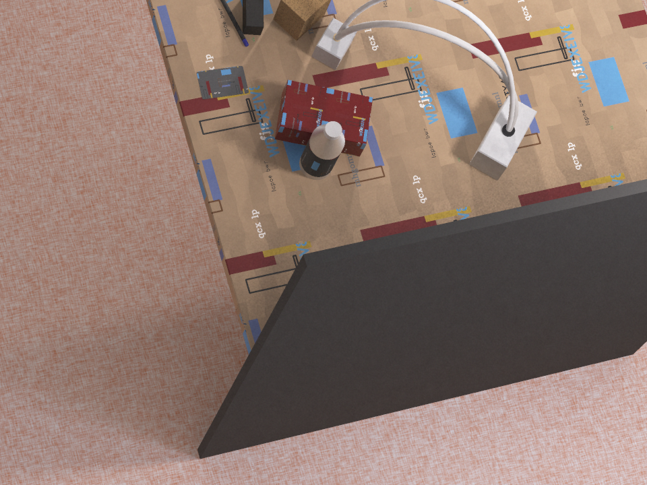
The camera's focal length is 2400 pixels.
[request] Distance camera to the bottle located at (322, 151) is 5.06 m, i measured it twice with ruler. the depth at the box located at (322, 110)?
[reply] roughly 5.18 m
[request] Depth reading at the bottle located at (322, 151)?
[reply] 5.06 m
